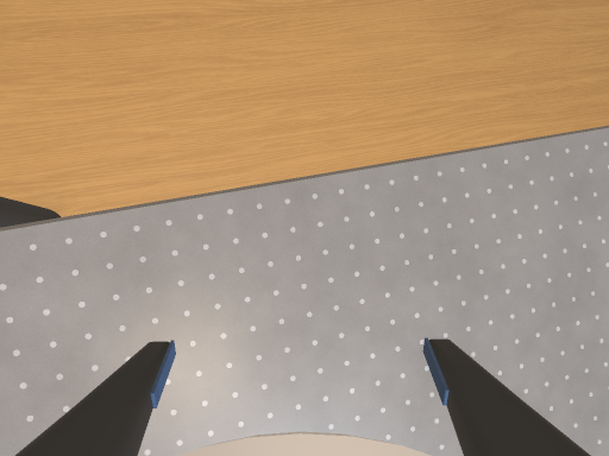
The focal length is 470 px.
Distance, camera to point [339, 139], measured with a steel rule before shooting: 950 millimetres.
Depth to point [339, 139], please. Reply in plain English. It's 950 millimetres away.
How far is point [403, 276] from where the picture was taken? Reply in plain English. 266 millimetres.
